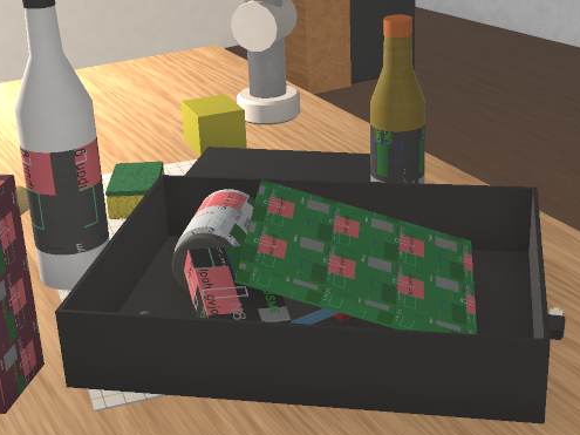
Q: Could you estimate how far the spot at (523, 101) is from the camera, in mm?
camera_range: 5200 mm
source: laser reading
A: 5200
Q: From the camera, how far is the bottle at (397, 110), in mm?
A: 1414
